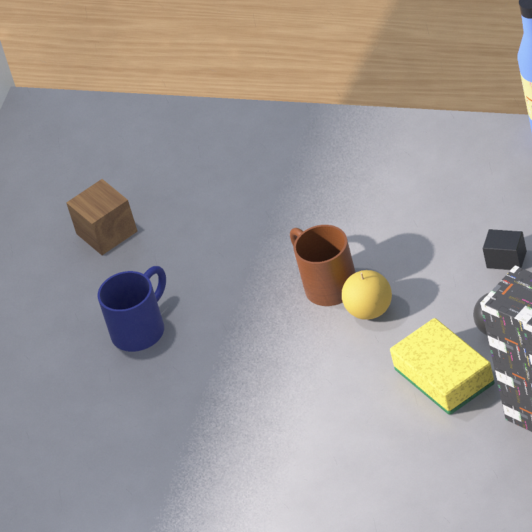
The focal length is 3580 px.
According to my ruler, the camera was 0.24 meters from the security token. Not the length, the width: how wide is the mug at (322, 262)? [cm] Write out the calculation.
Depth ≈ 451.7 cm
Endpoints: (299, 270), (351, 257)
Span in pixels = sqrt((351 - 299)^2 + (270 - 257)^2) = 54 px
True span = depth * span in pixels / focal length = 451.7 * 54 / 3580 = 6.8 cm
